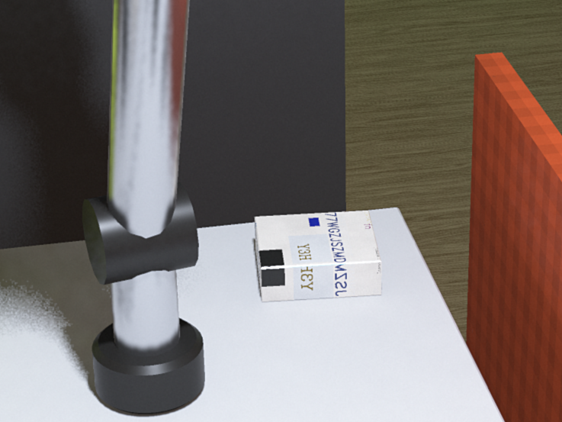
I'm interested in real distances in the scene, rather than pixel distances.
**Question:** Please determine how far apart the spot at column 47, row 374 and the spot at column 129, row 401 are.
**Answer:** 75 mm

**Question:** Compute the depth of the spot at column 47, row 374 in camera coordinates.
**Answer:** 1127 mm

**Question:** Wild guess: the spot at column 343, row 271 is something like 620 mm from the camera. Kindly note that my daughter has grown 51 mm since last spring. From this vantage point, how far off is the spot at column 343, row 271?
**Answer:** 1189 mm

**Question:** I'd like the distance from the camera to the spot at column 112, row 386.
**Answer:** 1079 mm

